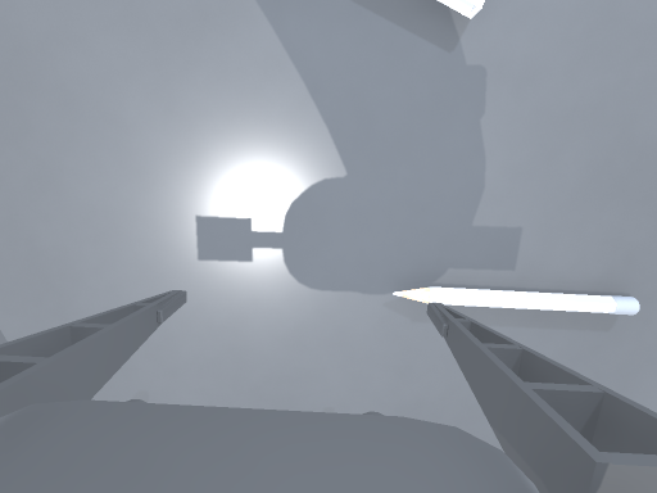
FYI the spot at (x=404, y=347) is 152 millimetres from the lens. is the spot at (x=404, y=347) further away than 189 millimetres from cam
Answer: no
